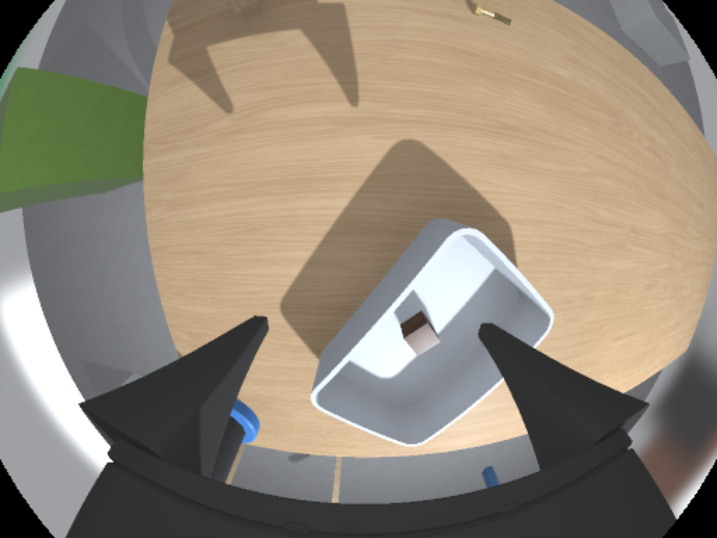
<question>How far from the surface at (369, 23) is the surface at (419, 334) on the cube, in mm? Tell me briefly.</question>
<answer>272 millimetres or so.</answer>
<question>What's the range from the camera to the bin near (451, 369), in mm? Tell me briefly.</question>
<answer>I'd say 235 millimetres.</answer>
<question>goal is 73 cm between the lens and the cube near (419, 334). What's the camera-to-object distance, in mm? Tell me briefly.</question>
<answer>It's about 196 millimetres away.</answer>
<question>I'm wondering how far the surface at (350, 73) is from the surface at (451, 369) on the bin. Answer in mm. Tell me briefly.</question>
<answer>About 290 millimetres apart.</answer>
